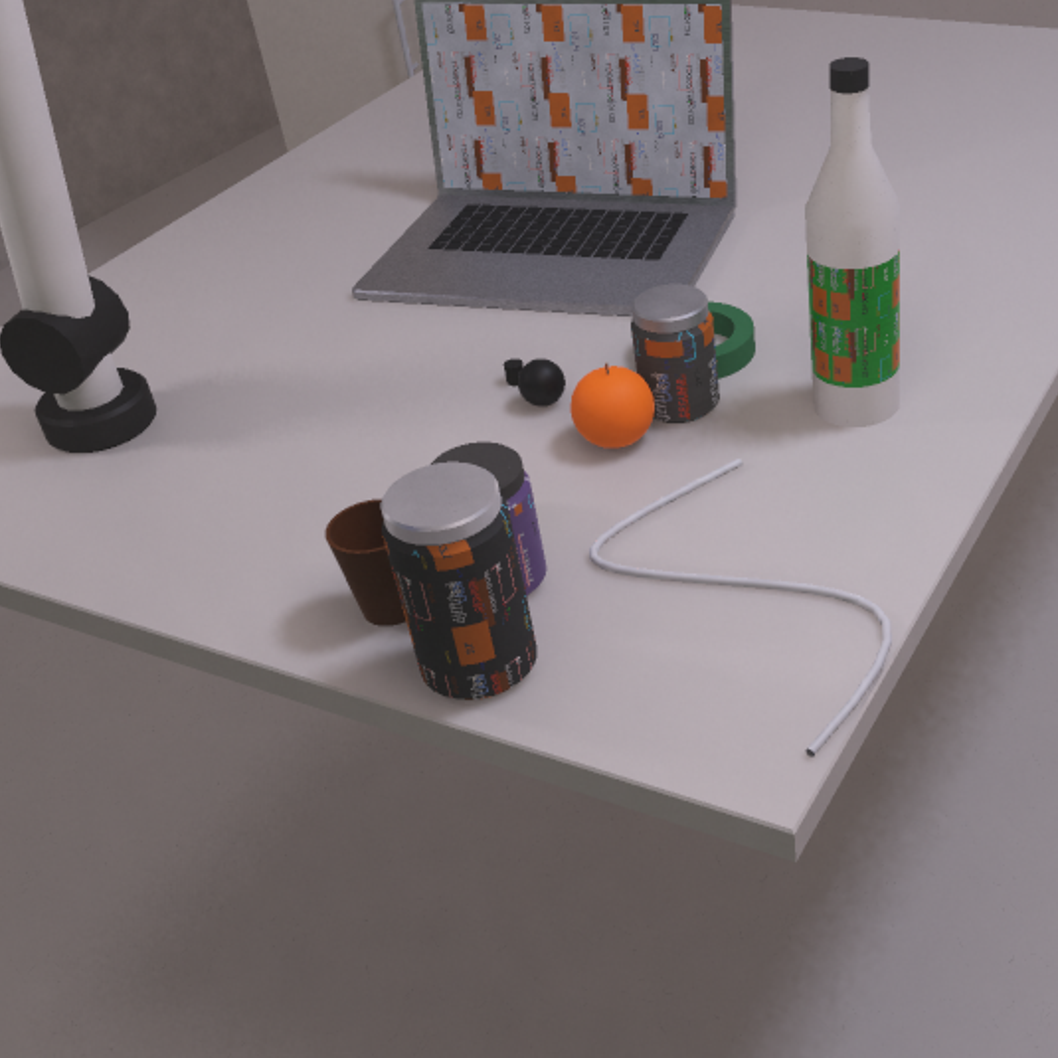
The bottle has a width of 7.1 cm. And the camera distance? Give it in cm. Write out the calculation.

Physical size ≈ 7.1 cm (given)
Edges: (807, 242), (898, 242)
Apparent size = 898 - 807 = 91 px
Focal length ≈ 1460 px
Distance = focal length · physical size / apparent size = 1460 · 7.1 / 91 = 113.9 cm
